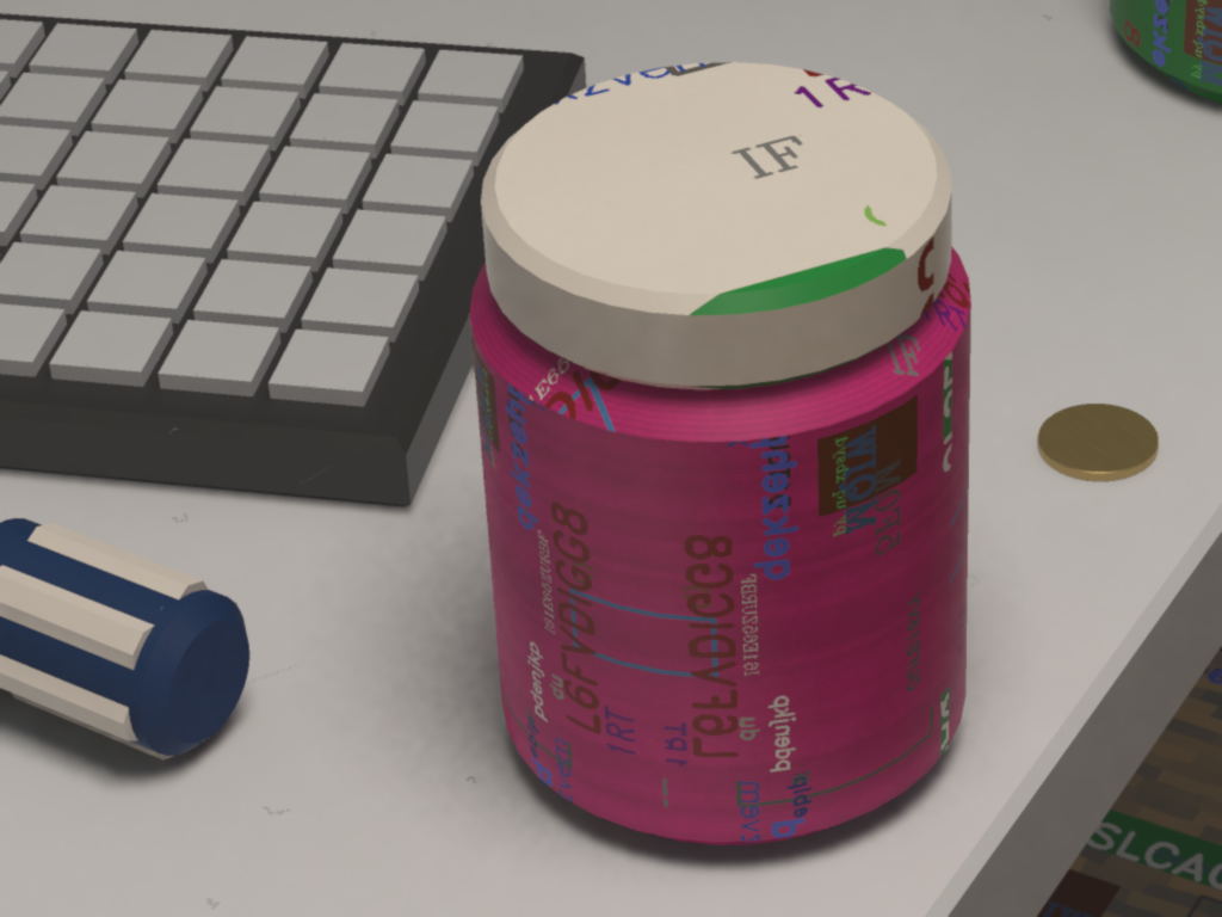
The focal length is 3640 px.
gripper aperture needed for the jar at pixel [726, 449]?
Maybe 6.8 cm.

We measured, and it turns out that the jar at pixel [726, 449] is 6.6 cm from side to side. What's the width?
It's 6.6 cm.

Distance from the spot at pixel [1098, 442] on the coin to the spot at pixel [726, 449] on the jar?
It comes to 13.4 cm.

